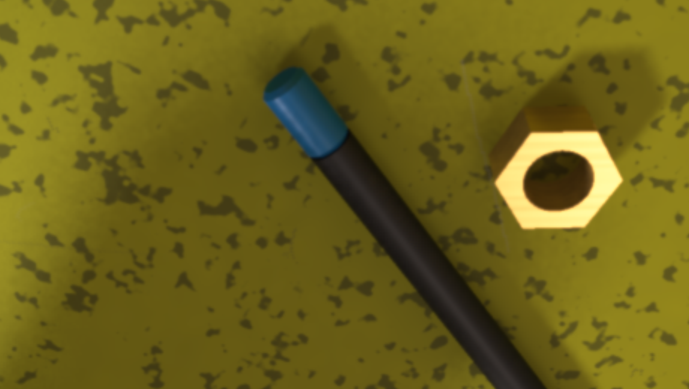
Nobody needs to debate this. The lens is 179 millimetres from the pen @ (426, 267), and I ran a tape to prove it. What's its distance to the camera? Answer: 179 millimetres
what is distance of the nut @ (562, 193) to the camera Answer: 175 millimetres
